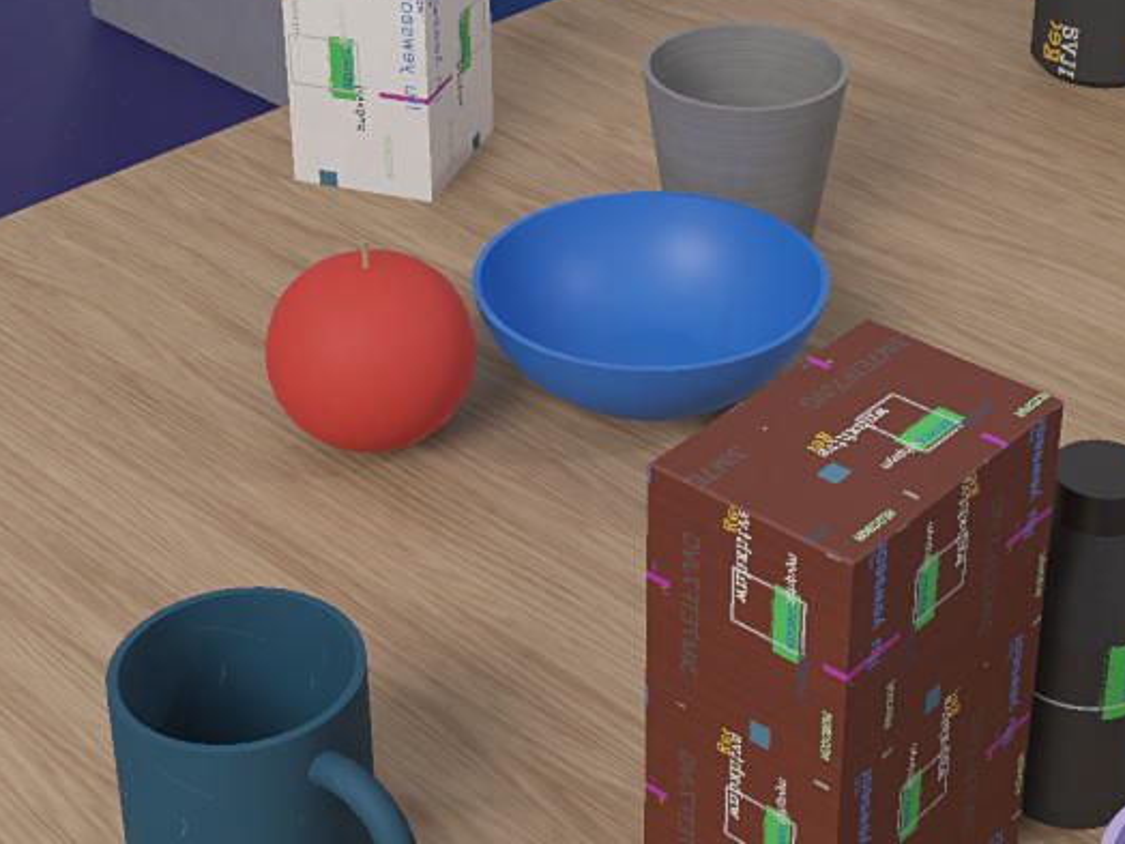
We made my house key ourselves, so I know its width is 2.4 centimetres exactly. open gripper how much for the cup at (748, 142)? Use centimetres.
7.7 centimetres
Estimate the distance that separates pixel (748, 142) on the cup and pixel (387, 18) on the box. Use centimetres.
17.4 centimetres
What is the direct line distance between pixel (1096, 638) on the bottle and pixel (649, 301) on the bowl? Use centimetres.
32.8 centimetres
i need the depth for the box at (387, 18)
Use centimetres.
102.4 centimetres
